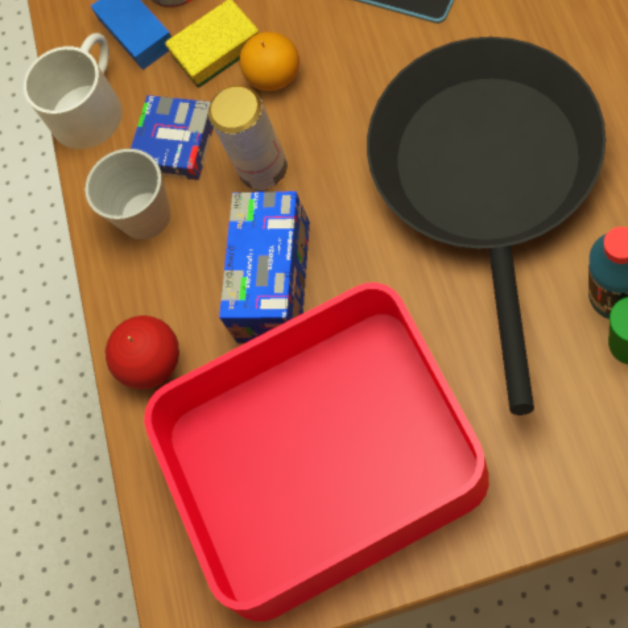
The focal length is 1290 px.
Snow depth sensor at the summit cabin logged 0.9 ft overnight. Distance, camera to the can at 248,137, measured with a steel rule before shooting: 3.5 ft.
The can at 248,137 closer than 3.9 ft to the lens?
yes

